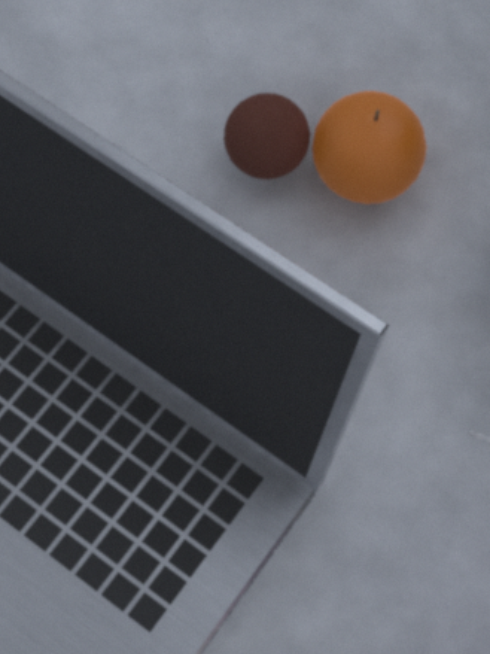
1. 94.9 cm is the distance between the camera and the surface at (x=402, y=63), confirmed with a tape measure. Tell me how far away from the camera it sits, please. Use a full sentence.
The surface at (x=402, y=63) has a depth from the camera of 94.9 cm.
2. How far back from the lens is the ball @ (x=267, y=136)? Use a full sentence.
The range from the camera to the ball @ (x=267, y=136) is 85.9 cm.
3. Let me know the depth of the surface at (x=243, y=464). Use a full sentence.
Relative to the camera, the surface at (x=243, y=464) sits at a depth of 81.5 cm.
